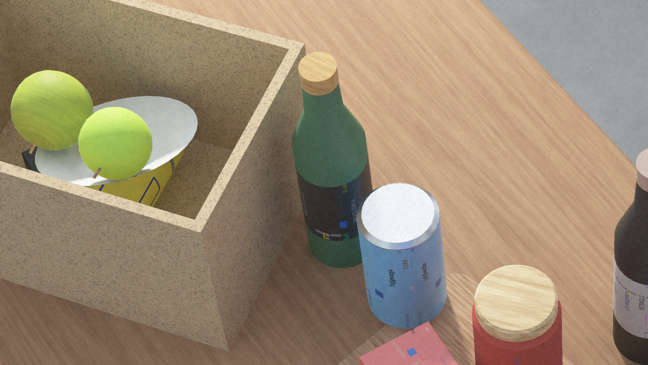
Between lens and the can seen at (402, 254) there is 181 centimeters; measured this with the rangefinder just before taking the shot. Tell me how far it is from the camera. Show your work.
Depth ≈ 181.0 cm (as stated)
So the depth is 181.0 cm.
